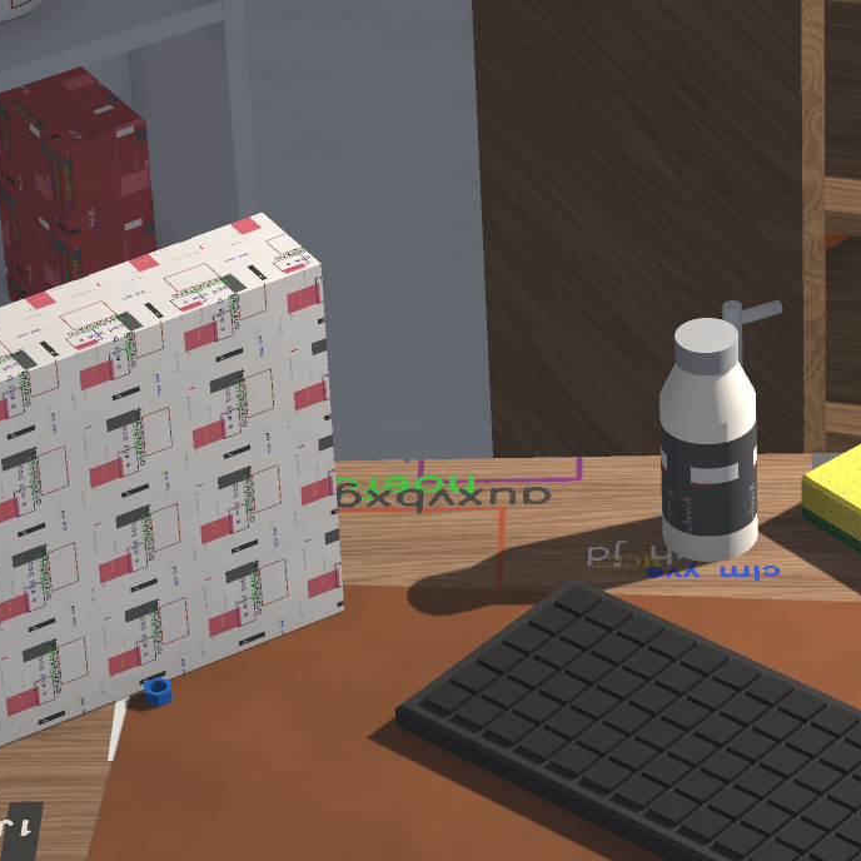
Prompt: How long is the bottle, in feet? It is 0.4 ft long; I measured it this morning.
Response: 0.4 ft

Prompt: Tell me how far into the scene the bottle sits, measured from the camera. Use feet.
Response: 8.3 ft

